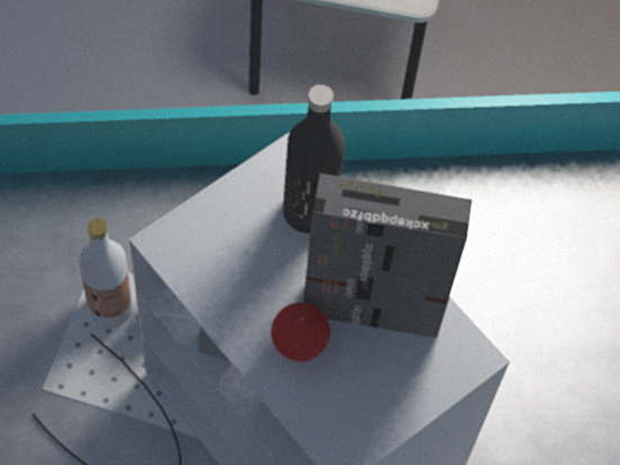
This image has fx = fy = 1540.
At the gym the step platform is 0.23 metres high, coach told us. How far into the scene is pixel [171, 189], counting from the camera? Roughly 2.76 metres.
